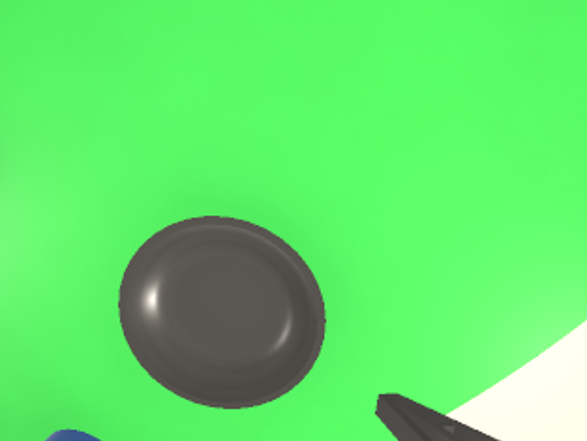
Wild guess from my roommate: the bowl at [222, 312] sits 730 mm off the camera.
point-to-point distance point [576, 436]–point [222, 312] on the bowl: 1580 mm
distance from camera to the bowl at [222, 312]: 172 mm
